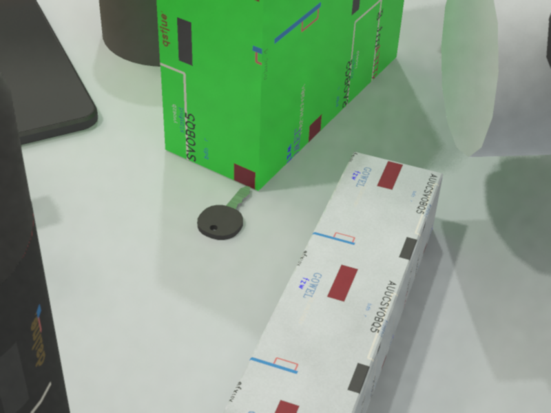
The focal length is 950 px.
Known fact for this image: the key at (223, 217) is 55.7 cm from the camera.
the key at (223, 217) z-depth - 55.7 cm
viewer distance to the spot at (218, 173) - 59.1 cm
